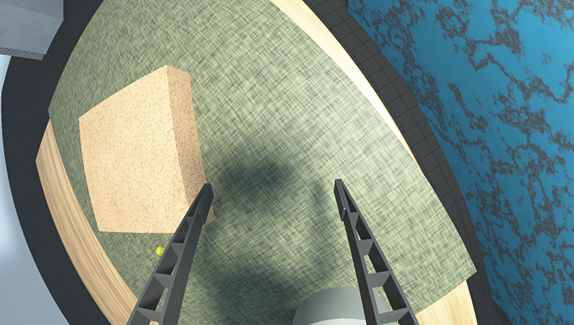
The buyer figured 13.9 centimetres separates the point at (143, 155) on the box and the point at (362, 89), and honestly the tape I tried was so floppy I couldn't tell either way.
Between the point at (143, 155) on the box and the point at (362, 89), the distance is 20.8 centimetres.
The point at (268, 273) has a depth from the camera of 22 centimetres.
